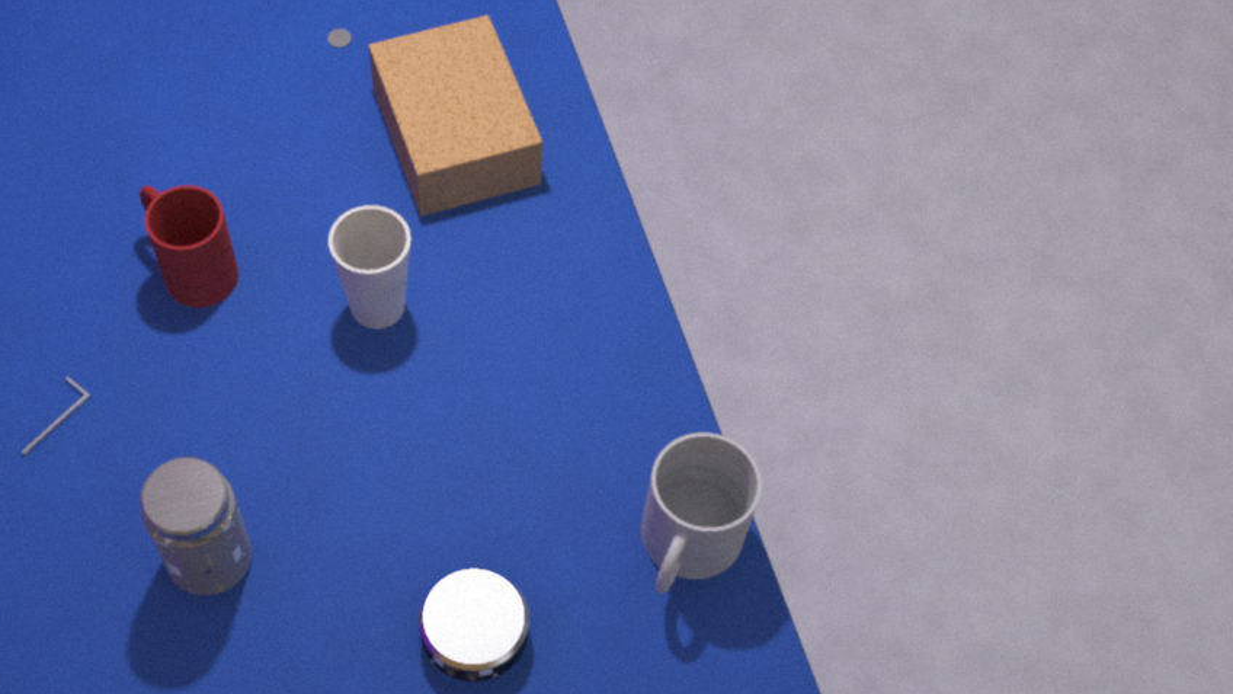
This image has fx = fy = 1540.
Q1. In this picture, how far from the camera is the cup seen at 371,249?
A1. about 1318 mm

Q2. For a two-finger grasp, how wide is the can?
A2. about 84 mm

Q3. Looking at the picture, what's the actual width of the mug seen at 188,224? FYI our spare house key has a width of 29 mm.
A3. about 63 mm

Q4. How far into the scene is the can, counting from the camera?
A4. about 1179 mm

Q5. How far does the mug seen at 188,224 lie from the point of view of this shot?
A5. about 1345 mm

